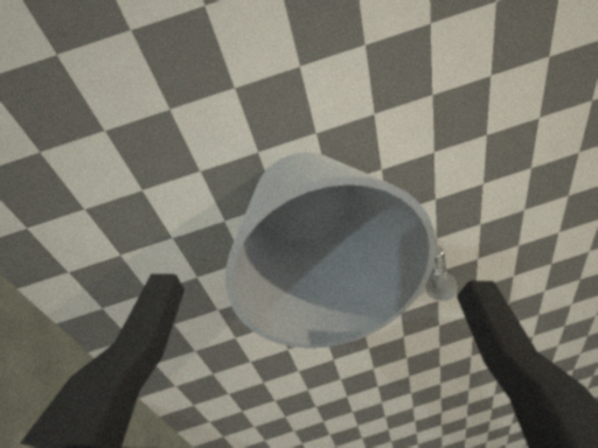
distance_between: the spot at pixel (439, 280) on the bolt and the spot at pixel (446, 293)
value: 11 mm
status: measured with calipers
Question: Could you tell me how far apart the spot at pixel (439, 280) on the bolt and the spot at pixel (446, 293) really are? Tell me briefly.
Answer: Based on your figure, 11 mm.

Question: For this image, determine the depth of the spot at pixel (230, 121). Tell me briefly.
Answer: 157 mm.

